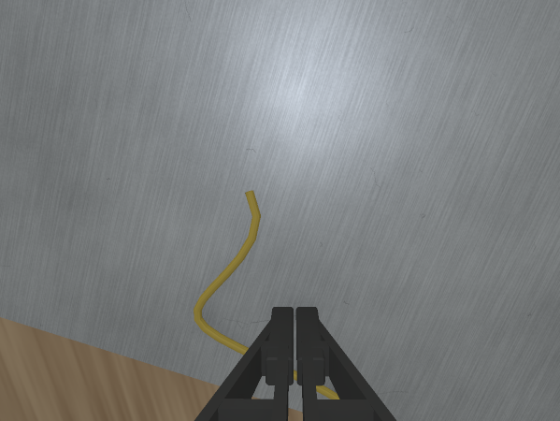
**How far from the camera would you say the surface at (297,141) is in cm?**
The depth is 12.4 cm.

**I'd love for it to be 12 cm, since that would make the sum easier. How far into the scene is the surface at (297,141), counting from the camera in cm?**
Depth: 12.4 cm.

